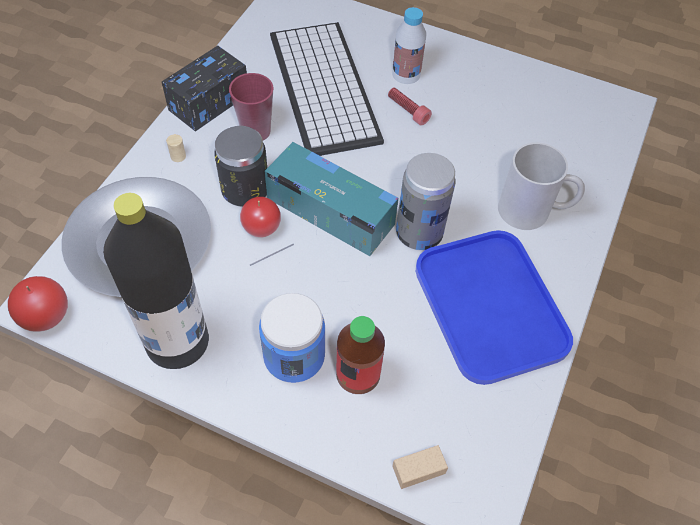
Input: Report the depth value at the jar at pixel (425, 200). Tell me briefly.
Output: About 102.6 cm from the camera.
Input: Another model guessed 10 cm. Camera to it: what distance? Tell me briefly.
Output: 102.6 cm from the camera.
